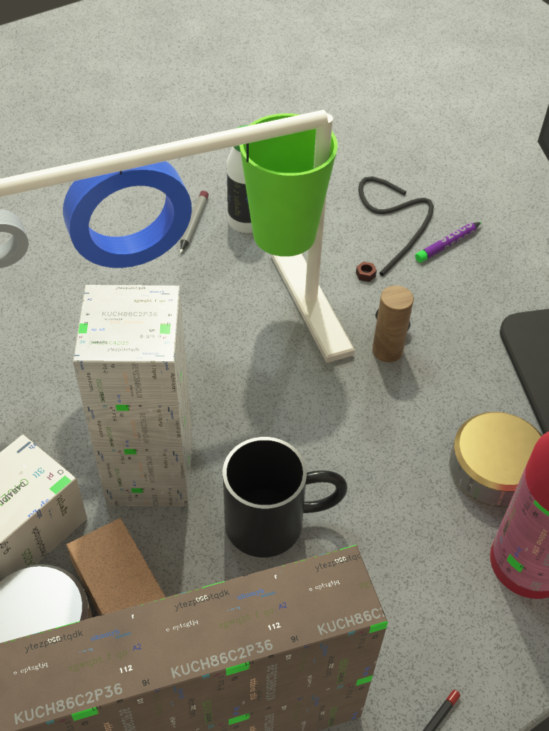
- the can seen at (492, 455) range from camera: 832 mm.
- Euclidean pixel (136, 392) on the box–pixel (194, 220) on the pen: 394 mm.
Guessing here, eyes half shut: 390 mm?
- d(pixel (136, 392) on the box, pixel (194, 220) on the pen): 394 mm.
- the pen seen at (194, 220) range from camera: 1050 mm.
